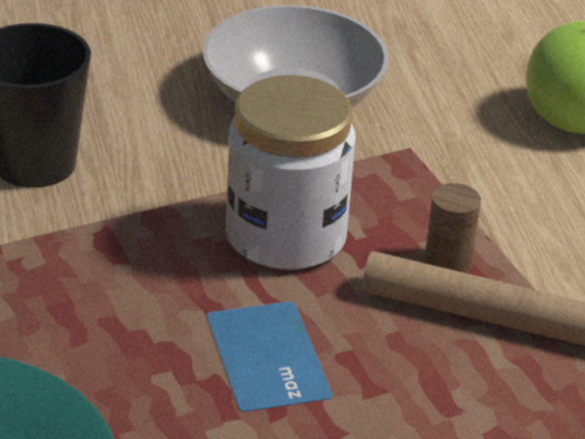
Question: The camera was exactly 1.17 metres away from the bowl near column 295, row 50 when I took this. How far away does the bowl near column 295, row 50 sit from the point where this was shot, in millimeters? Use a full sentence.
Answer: In camera coordinates, the bowl near column 295, row 50 has a depth of 1170 millimeters.

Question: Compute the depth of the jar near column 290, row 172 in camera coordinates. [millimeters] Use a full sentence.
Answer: The camera depth at the jar near column 290, row 172 is 950 millimeters.

